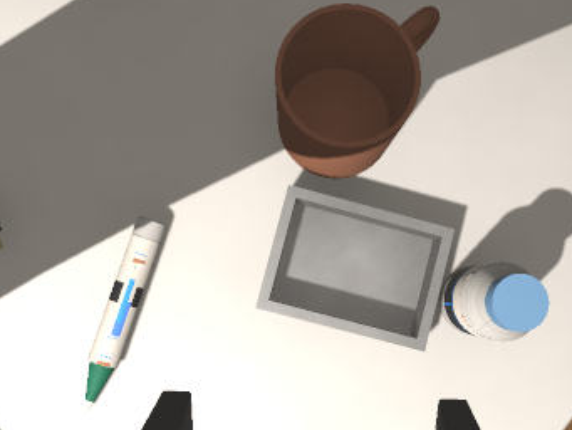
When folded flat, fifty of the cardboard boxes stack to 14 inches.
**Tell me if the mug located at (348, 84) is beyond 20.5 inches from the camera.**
no

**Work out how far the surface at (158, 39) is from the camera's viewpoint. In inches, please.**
17.6 inches

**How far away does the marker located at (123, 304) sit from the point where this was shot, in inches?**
16.2 inches

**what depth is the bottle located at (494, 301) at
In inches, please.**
13.3 inches

